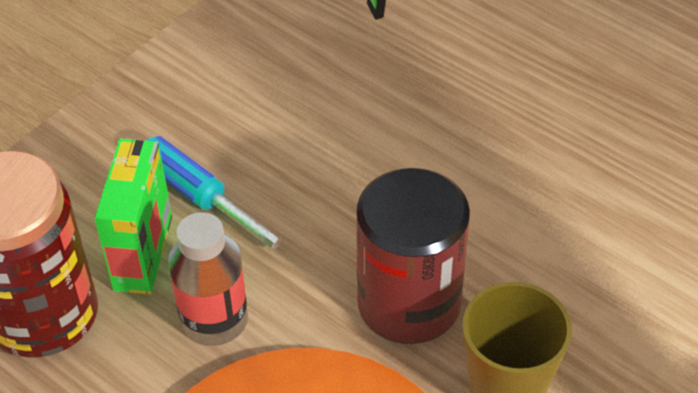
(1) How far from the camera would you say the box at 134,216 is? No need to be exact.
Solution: approximately 89 cm
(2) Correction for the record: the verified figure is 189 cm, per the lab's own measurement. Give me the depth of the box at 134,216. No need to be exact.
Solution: 189 cm
